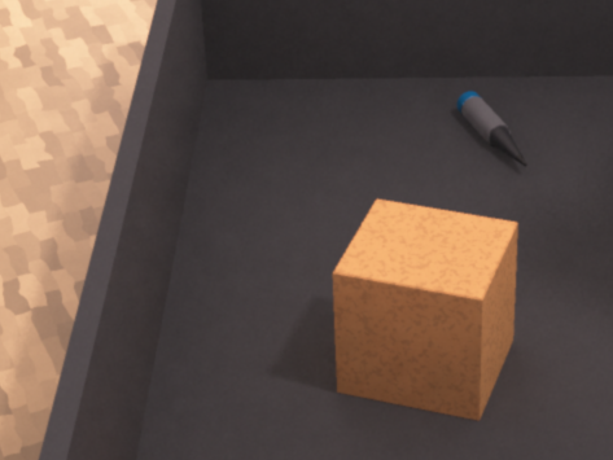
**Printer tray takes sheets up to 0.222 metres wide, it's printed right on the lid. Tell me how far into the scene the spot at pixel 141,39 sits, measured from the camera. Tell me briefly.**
1.234 metres or so.

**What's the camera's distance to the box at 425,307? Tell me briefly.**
About 0.835 metres.

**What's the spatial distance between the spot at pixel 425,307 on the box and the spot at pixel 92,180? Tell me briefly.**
approx 0.321 metres

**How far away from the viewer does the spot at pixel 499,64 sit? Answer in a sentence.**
Its depth is about 1.156 metres.

